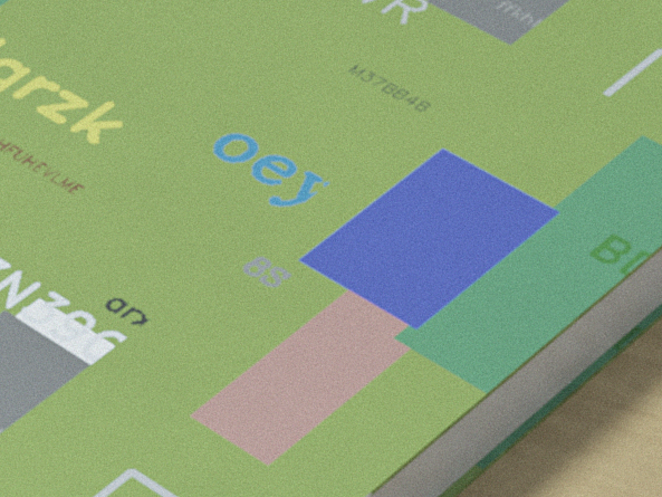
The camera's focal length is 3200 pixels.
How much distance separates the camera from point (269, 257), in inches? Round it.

around 19 inches

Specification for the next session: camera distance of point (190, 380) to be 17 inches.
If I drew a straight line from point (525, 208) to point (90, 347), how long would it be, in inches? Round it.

around 3 inches

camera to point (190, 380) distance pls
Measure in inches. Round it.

around 18 inches

